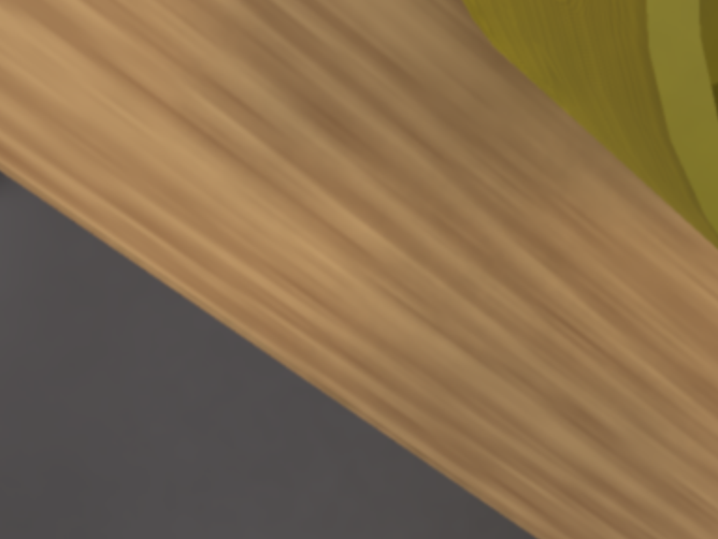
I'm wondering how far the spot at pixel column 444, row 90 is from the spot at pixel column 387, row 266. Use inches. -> Around 1.2 in, point to point.
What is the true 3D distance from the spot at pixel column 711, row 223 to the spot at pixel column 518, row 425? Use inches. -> 4.7 in or so.
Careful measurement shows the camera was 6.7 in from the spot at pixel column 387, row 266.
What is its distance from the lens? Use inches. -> I'll go with the given 6.7 in.
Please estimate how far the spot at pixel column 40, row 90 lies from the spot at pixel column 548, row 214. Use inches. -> 3.3 in
